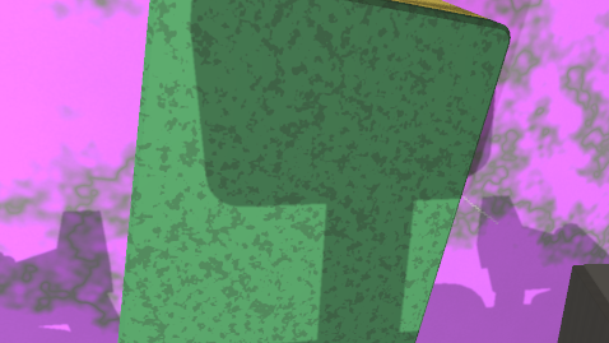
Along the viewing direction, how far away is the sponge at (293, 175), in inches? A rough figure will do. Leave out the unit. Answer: 4
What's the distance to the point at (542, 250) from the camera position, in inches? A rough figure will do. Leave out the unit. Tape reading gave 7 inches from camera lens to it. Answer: 7
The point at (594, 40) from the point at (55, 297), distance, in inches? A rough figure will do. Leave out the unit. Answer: 6
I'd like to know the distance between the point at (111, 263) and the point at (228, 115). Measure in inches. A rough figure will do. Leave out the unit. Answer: 3
